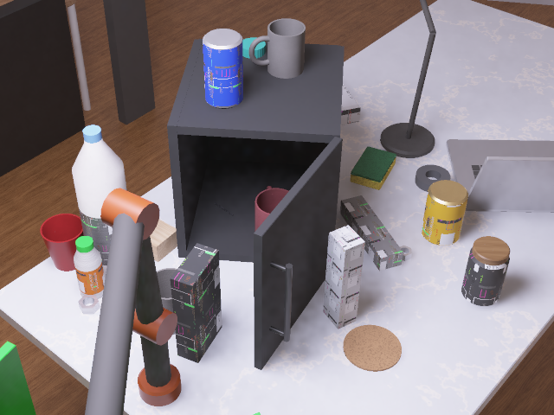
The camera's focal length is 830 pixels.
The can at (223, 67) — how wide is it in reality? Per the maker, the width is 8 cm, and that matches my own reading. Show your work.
Physical span ≈ 8.0 cm (from the question)
No estimate is needed, so the answer is 8.0 cm.
